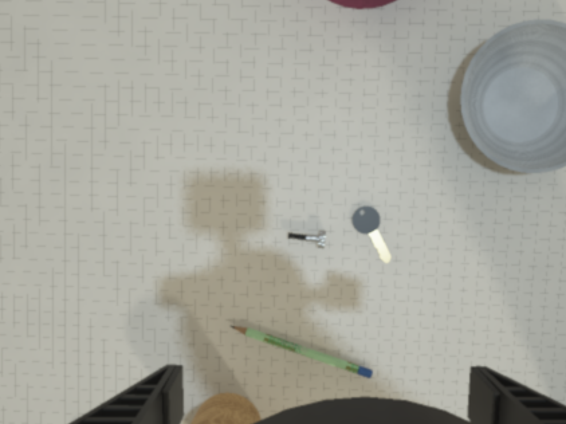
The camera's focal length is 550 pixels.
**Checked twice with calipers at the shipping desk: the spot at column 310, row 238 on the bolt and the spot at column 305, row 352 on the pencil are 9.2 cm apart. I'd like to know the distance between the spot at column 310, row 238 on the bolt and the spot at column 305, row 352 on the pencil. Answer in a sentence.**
I get 9.2 cm.

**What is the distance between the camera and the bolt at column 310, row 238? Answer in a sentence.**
That's 42.8 cm.

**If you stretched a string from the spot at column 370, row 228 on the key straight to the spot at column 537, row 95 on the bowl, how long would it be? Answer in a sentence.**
It comes to 16.1 cm.

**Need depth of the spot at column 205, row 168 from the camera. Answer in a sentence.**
The depth is 44.2 cm.

